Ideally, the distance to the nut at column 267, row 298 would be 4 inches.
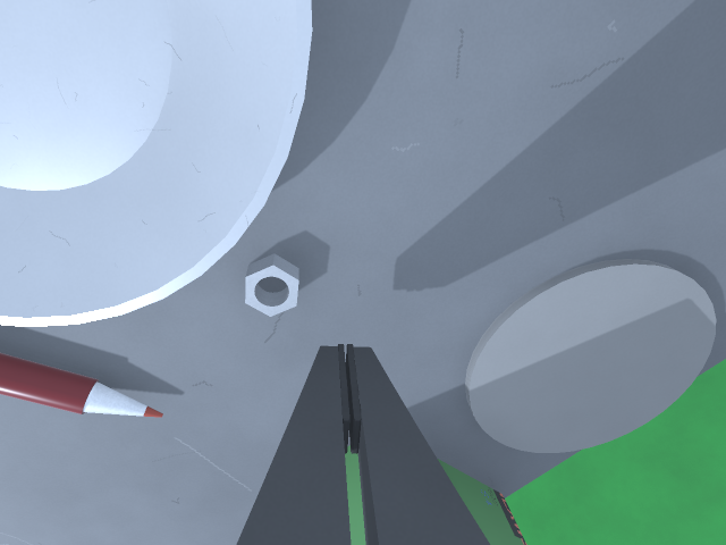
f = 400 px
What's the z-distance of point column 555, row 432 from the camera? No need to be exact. 7 inches
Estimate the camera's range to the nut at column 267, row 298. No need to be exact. 5 inches
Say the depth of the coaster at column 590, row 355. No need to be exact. 6 inches
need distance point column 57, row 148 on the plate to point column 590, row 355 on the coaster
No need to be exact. 7 inches
